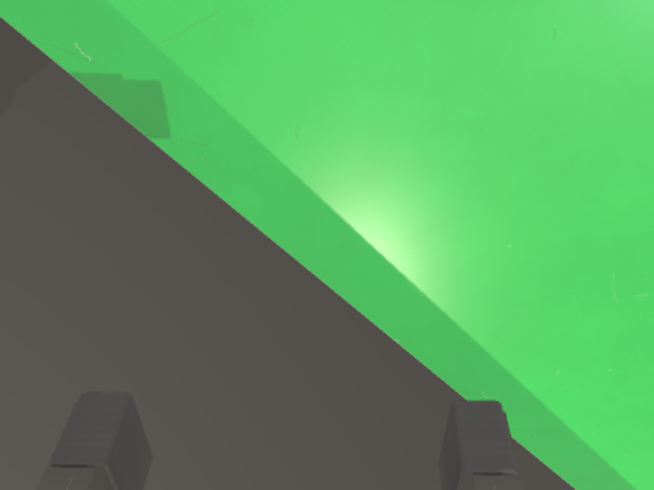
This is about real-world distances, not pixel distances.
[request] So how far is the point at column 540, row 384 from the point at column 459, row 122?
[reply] 20.3 cm
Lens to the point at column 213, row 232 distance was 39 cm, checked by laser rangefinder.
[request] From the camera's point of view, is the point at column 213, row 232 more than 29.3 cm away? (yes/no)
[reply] yes
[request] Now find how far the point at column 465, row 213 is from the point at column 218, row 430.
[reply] 17 cm
